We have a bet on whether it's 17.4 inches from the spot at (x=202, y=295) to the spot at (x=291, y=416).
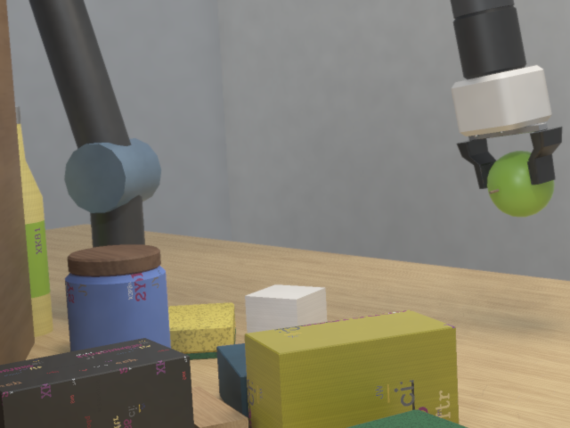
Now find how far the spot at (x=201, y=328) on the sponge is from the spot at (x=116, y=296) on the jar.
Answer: Somewhere around 4.4 inches.
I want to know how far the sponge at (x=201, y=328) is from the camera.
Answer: Estimated at 38.2 inches.
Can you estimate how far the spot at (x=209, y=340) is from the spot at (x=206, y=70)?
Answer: About 138.1 inches, straight-line.
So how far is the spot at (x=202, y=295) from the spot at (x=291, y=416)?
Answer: My estimate is 22.9 inches.
